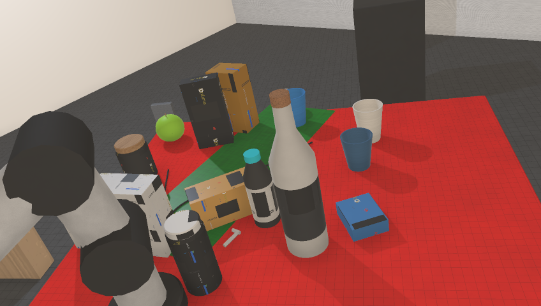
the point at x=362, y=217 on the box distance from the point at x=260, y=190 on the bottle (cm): 18.9
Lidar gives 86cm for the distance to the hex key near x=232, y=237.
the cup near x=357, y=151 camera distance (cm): 93.8
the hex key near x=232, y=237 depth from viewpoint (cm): 86
